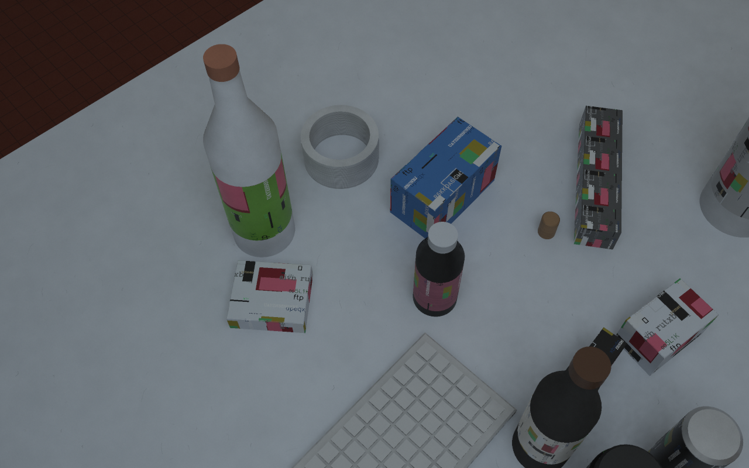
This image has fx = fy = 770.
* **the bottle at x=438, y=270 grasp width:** 5 cm
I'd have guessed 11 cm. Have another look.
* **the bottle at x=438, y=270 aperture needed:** 5 cm
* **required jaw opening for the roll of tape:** 9 cm
